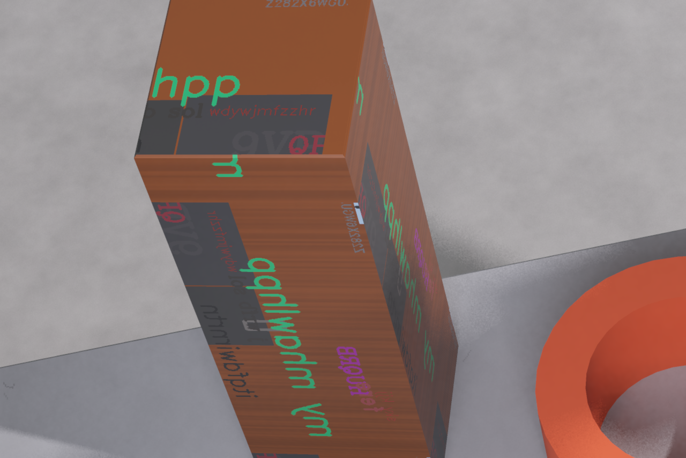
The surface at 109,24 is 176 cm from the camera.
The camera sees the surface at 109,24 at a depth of 176 cm.
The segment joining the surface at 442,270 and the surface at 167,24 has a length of 93 cm.
